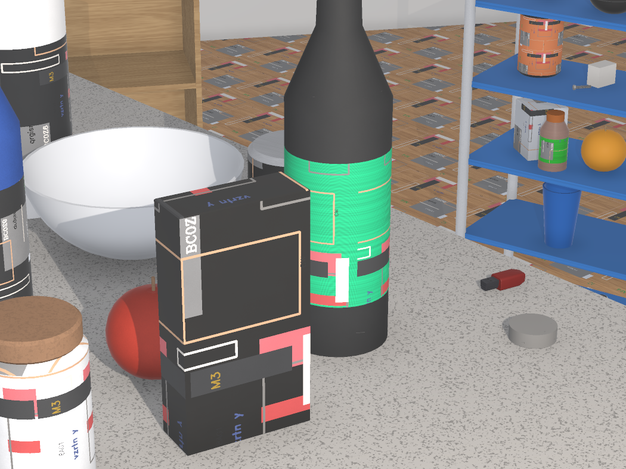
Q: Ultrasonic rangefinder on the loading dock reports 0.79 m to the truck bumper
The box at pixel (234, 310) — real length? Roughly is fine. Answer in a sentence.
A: The true length of the box at pixel (234, 310), not its pixel size, is 0.17 m.
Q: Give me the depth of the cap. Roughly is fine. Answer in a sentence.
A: The camera is separated from the cap by 1.15 m.
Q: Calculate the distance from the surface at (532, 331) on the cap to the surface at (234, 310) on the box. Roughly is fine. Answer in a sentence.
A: The straight-line distance between the surface at (532, 331) on the cap and the surface at (234, 310) on the box is 0.27 m.
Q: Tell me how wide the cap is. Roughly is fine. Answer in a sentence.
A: Width-wise, the cap comes in at 0.03 m.
